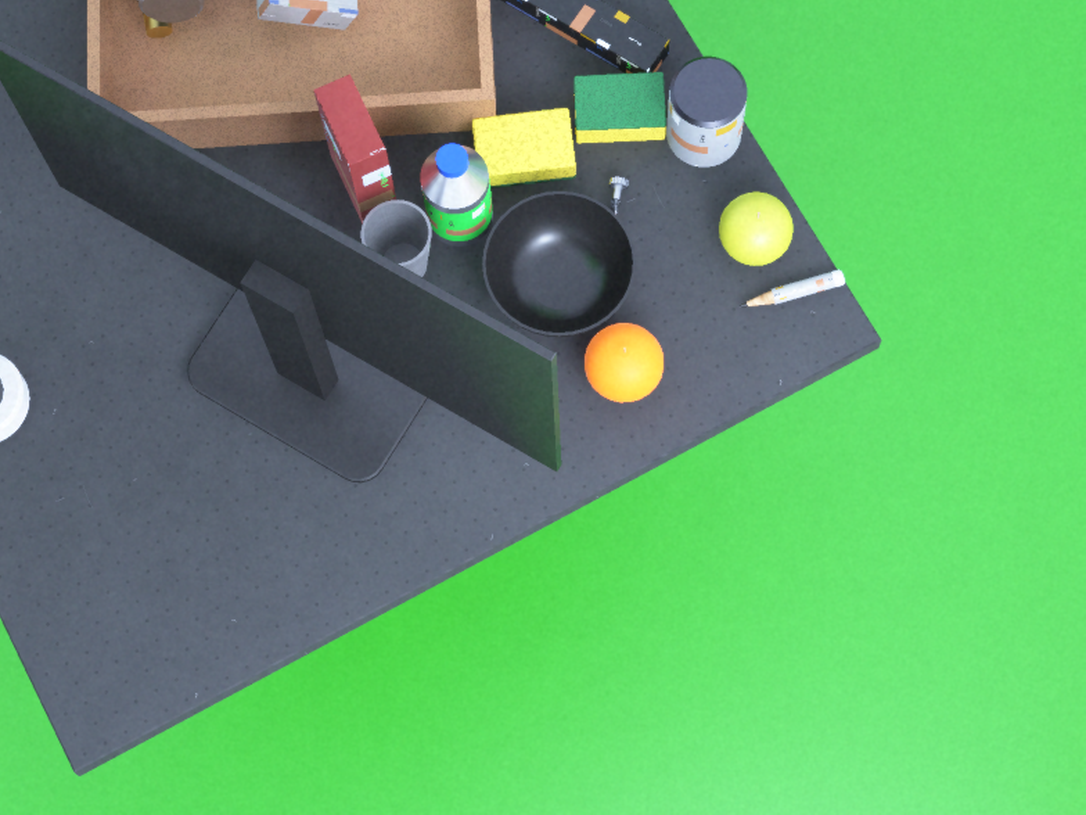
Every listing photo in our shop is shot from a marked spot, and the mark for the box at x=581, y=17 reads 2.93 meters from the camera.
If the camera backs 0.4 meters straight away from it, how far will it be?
3.33 meters
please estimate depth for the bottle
2.76 meters
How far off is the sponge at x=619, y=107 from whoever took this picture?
2.89 meters
